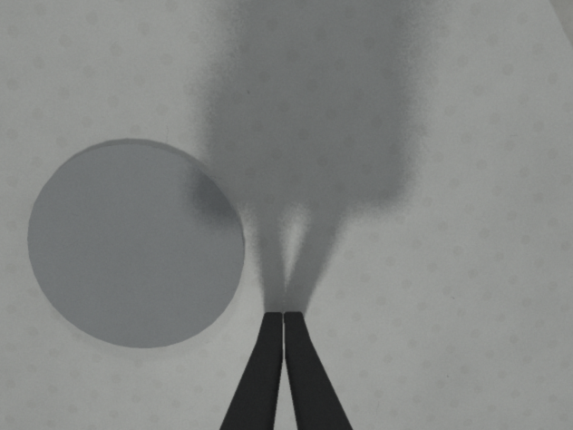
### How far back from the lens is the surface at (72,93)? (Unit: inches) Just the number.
5.5

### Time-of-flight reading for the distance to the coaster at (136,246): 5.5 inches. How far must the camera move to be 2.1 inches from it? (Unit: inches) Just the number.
3.4

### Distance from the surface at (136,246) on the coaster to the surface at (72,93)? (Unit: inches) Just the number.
2.3

